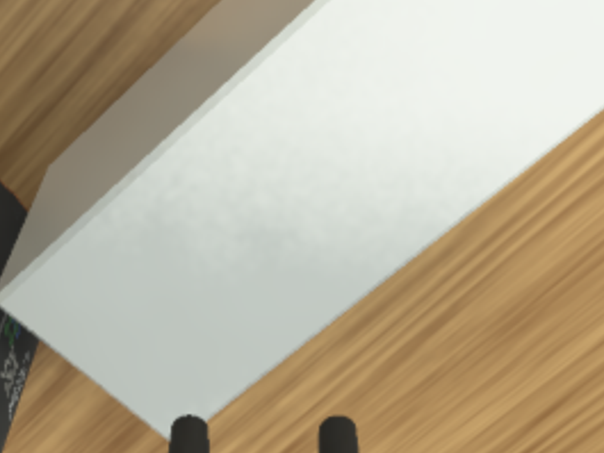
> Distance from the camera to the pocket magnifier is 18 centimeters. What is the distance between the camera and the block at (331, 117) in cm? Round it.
16 centimeters
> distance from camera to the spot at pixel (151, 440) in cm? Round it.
26 centimeters
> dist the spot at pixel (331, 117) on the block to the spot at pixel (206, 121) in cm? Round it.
2 centimeters
